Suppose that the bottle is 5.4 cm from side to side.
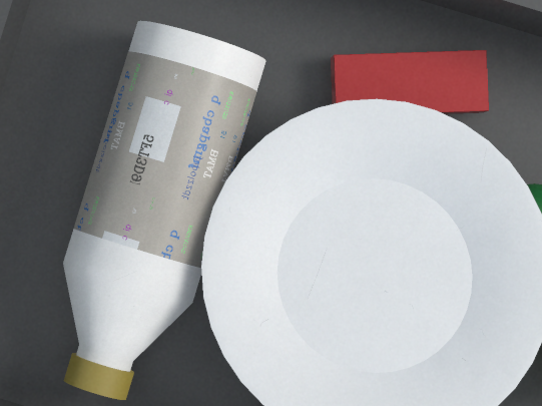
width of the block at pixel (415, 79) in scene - 2.2 cm
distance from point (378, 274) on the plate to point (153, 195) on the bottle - 10.2 cm
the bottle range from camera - 77.9 cm
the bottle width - 5.4 cm
